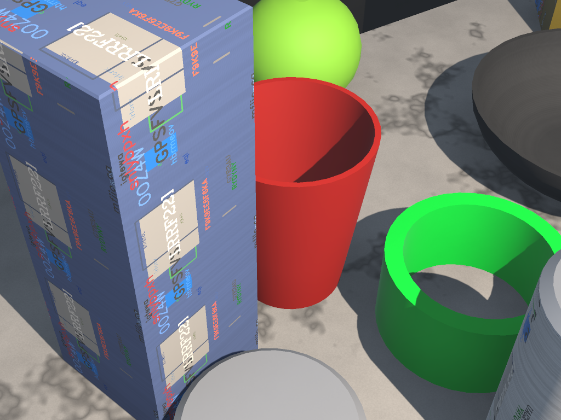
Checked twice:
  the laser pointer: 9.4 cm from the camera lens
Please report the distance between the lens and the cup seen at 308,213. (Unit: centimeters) 35.8 cm
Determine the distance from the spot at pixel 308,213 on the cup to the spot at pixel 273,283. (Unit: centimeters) 6.3 cm
